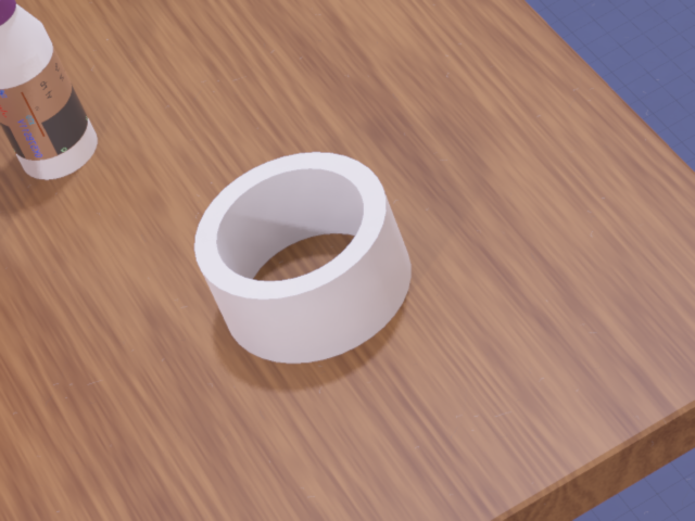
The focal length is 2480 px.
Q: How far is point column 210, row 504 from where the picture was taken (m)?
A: 1.175
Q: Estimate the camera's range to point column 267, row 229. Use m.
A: 1.267
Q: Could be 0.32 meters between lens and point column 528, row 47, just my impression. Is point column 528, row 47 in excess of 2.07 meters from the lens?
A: no
